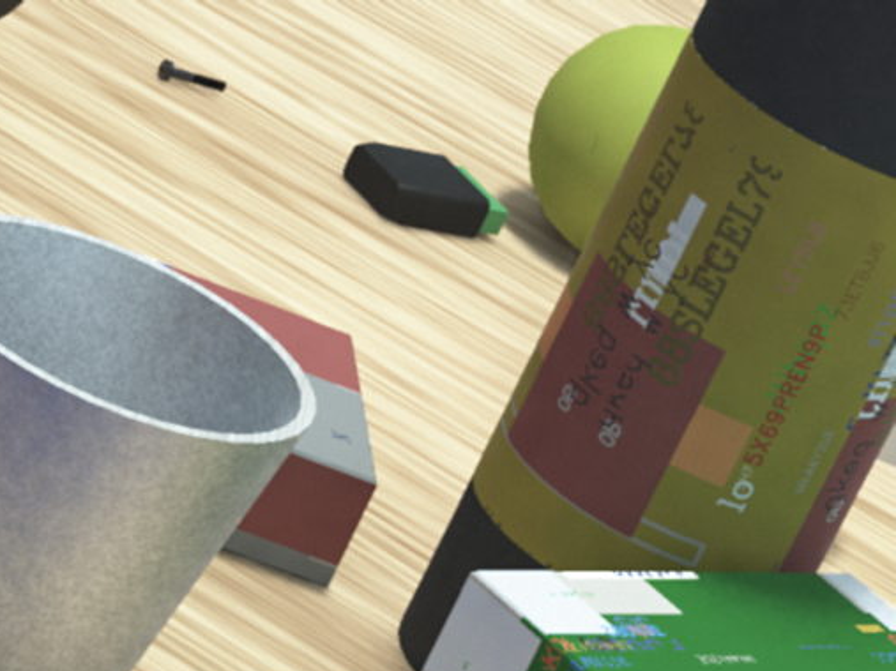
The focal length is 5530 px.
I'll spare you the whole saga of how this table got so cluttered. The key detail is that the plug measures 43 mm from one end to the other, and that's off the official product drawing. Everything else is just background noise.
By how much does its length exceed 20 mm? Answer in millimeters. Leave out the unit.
23
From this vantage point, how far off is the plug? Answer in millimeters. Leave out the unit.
1455
